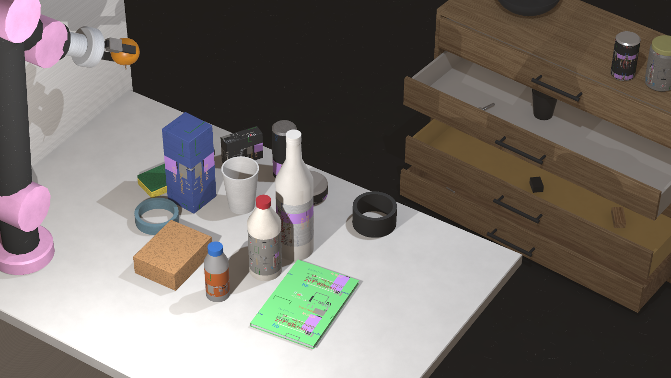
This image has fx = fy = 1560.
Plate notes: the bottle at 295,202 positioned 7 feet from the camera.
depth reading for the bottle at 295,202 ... 7 feet
